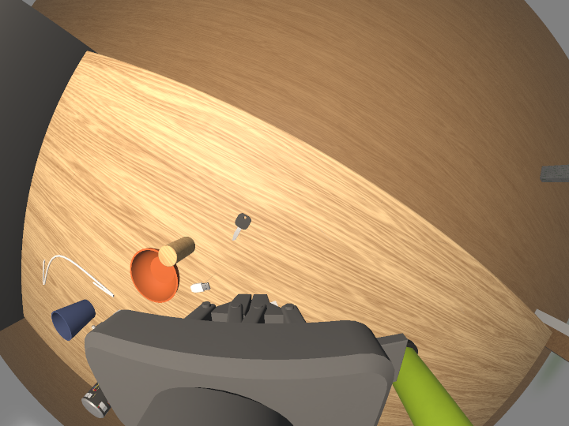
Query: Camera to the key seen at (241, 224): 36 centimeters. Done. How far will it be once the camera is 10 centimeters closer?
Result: 26 centimeters
